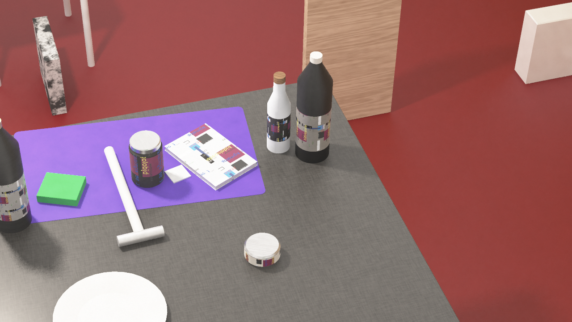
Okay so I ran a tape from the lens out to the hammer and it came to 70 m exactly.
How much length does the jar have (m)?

0.14 m

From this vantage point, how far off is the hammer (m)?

I think there's been a mix-up: it looks like 2.81 m, not 70 m.

